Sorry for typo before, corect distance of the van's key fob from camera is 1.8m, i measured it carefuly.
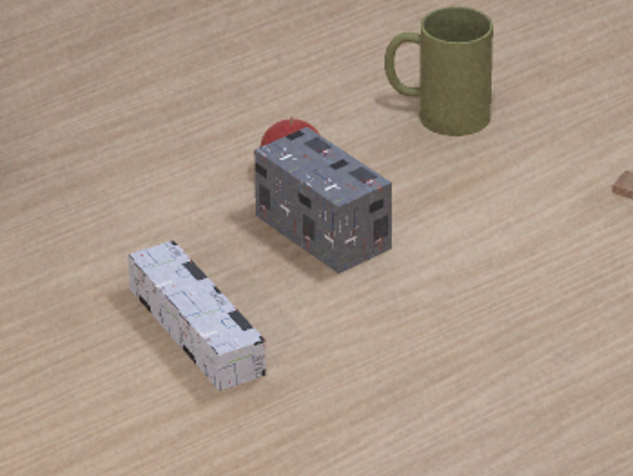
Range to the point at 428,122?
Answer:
3.26m.
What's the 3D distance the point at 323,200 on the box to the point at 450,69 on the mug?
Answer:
0.26m.
